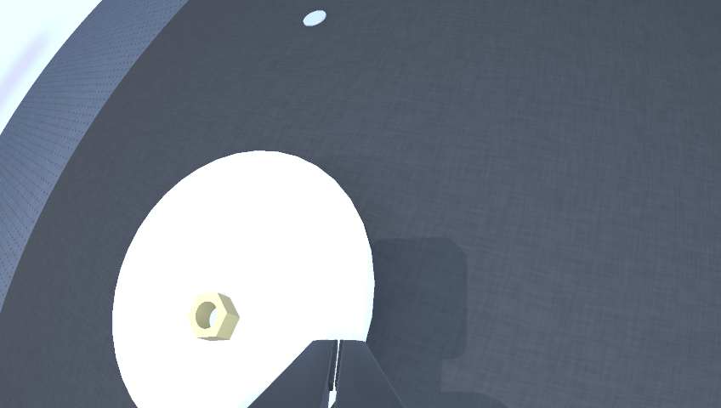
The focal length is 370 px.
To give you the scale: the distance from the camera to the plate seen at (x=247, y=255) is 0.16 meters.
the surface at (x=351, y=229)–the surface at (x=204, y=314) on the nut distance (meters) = 0.076
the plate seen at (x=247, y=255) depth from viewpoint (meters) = 0.16
